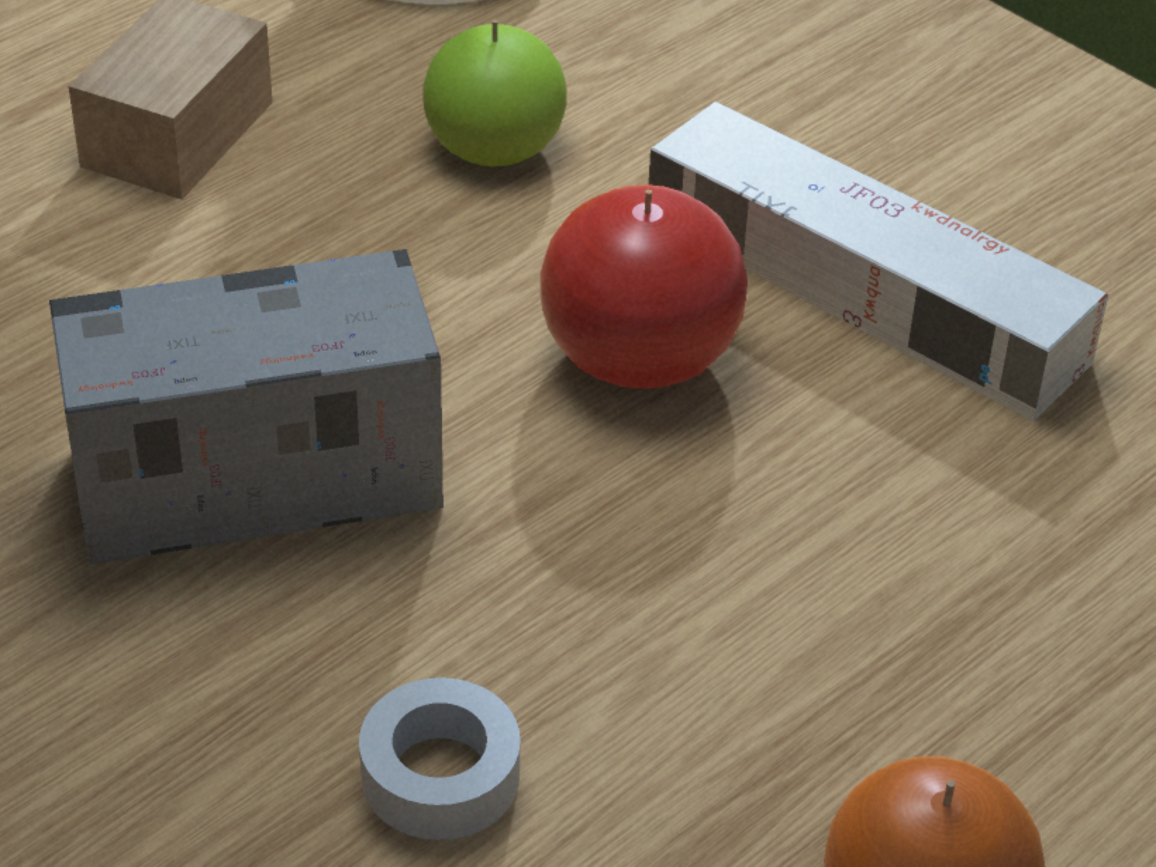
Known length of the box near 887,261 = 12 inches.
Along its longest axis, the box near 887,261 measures 12 inches.
